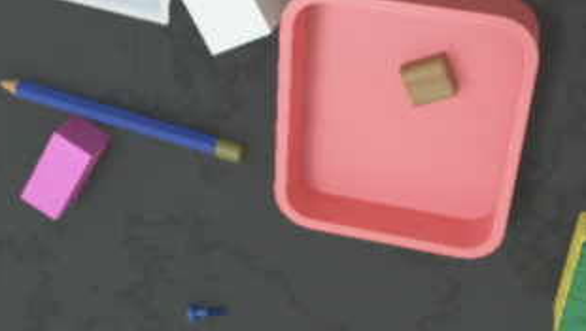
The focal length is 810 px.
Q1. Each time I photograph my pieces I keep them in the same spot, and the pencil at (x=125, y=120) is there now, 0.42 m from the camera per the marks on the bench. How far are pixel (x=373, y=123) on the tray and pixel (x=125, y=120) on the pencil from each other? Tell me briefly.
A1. Straight line: 0.129 m.

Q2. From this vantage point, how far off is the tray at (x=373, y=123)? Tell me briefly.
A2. 0.388 m from the camera.

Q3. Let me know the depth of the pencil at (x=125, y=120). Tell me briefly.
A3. No need to estimate: it's 0.42 m.

